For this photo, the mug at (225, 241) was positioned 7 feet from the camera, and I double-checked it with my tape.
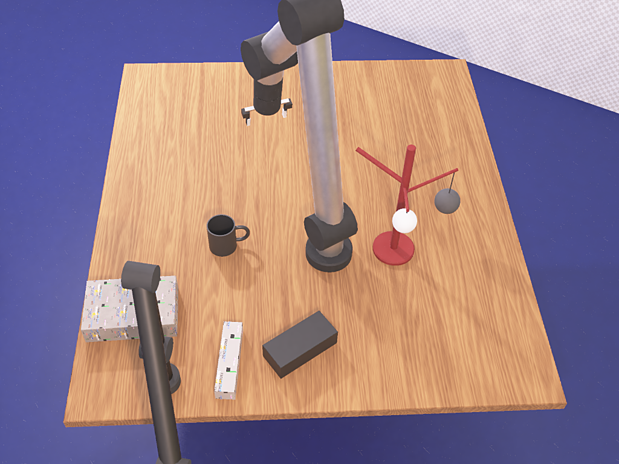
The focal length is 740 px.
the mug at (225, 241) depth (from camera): 7 feet
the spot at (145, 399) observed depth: 6.2 feet
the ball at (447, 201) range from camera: 7 feet
